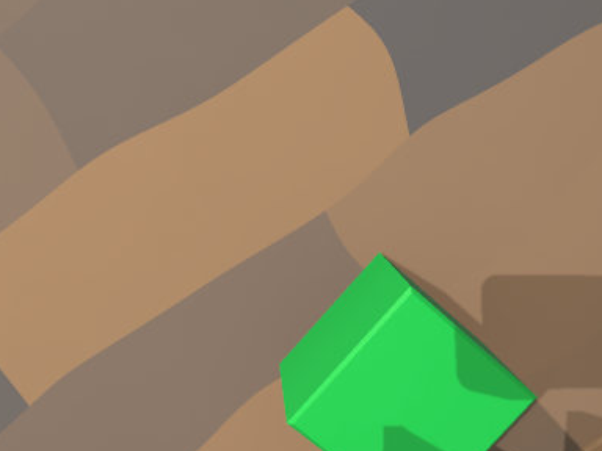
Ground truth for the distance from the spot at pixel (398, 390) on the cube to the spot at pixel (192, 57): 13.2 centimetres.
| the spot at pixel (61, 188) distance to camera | 26.3 centimetres. |
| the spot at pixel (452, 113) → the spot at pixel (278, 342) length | 10.6 centimetres. |
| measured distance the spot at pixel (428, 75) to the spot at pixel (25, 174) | 14.4 centimetres. |
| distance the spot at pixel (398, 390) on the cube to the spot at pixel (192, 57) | 13.2 centimetres. |
